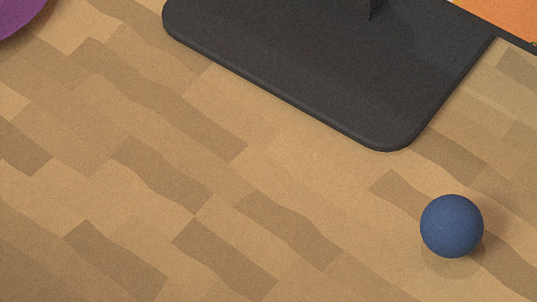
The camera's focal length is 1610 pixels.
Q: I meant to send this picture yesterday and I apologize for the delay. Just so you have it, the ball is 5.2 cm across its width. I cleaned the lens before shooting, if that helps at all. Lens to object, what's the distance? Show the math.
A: True size ≈ 5.2 cm, as given
Endpoints: (419, 226), (483, 226)
Size in pixels = 483 − 419 = 64 px
Distance = focal length × true size / size in pixels = 1610 × 5.2 / 64 = 130.8 cm
